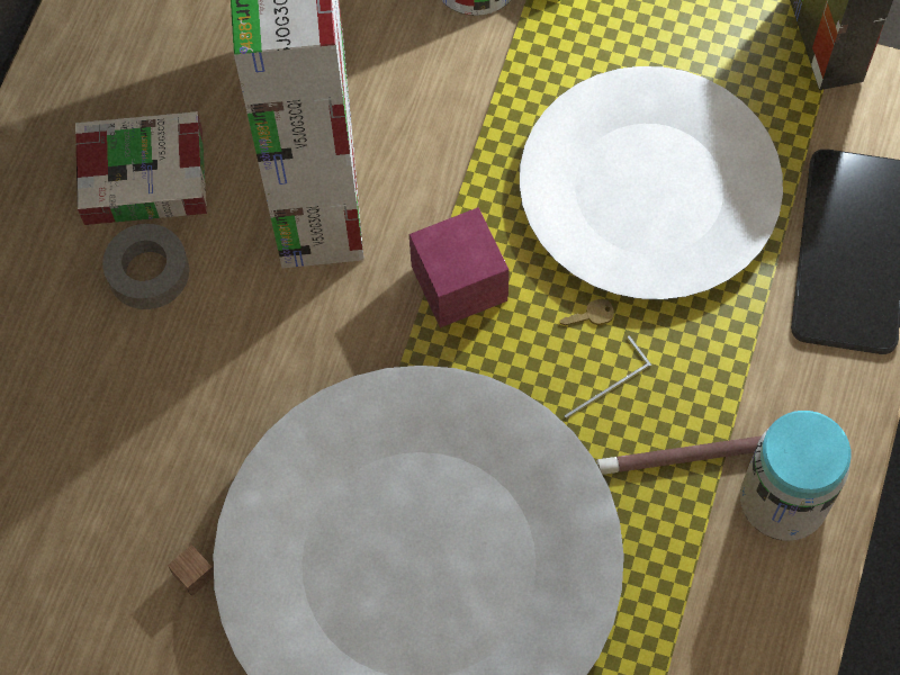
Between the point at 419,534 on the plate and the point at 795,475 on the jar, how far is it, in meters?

0.256 meters.

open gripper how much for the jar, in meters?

0.057 meters.

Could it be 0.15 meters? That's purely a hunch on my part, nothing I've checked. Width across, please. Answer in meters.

0.057 meters.

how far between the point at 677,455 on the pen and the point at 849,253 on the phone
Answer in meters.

0.201 meters.

